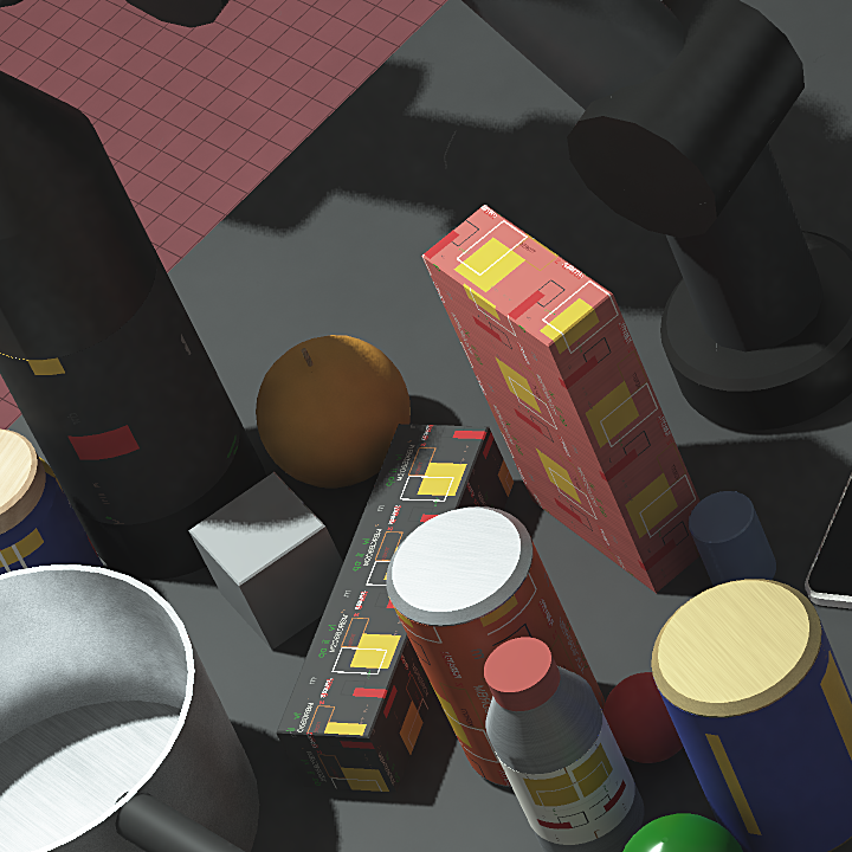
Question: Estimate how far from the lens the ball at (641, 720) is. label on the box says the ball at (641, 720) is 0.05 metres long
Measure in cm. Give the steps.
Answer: Physical size ≈ 5.0 cm (your figure)
Edges: (622, 680), (656, 761)
Size in the image = √((656 − 622)² + (761 − 680)²) = 88 px
Focal length ≈ 5860 px
Depth = focal length × physical size / size in the image = 5860 × 5.0 / 88 = 333.0 cm
